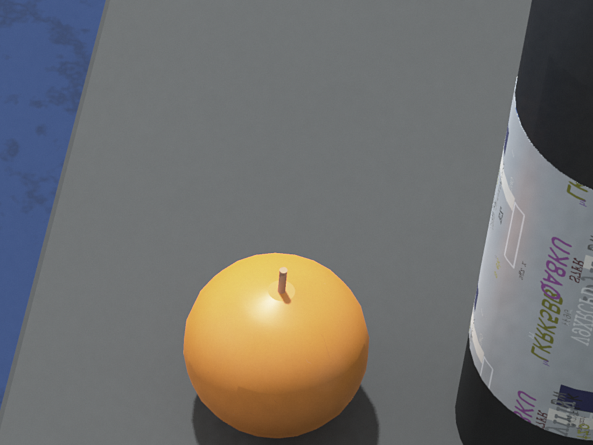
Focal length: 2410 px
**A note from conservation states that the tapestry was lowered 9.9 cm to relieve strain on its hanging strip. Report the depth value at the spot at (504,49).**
92.4 cm

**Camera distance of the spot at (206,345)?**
76.5 cm

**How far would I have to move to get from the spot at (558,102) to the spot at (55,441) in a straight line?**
22.2 cm

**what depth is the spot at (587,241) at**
68.8 cm

